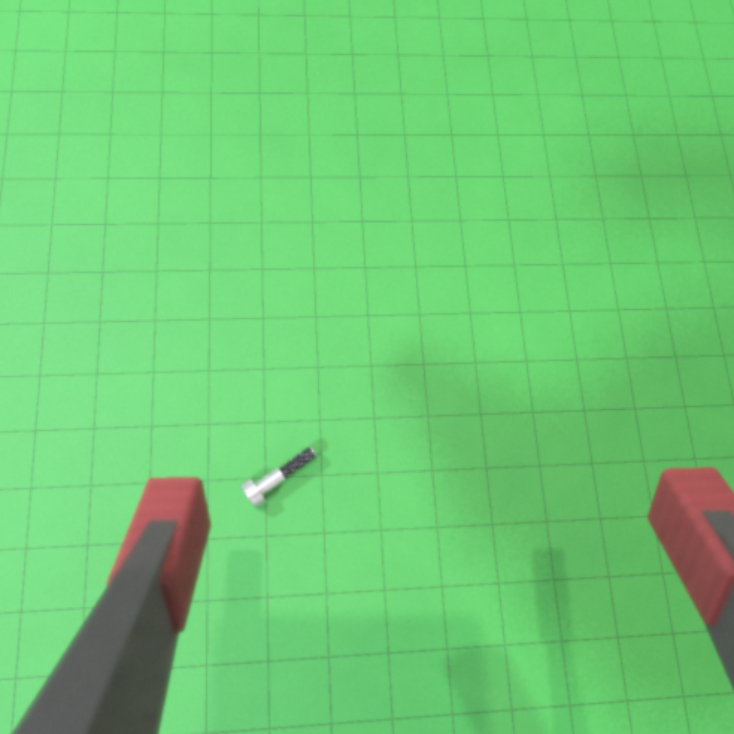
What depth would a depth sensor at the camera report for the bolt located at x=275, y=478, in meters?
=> 0.157m
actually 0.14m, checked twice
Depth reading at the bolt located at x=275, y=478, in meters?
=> 0.14m
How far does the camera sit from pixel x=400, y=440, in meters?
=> 0.15m
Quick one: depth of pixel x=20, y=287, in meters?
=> 0.152m
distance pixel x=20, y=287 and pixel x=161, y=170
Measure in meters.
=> 0.046m
